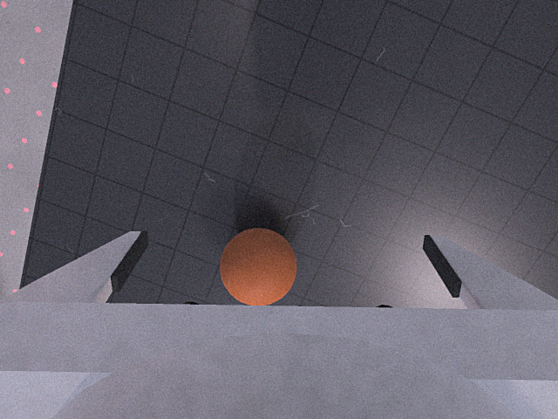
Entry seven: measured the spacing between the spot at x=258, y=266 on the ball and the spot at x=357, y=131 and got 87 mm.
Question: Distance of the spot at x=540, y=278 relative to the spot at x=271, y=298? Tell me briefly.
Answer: 158 mm

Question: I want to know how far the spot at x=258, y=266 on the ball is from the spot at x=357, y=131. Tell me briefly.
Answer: Straight line: 87 mm.

